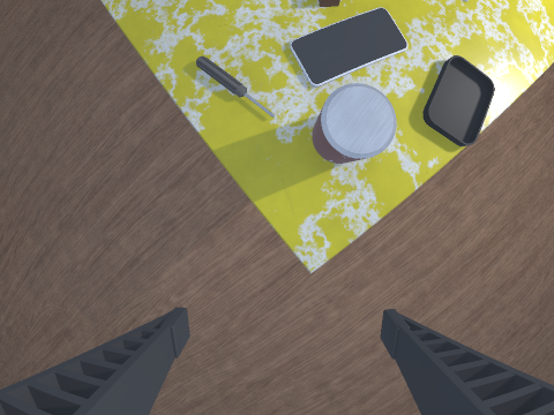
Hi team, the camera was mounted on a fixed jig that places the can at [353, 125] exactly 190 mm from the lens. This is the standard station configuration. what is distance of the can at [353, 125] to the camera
190 mm

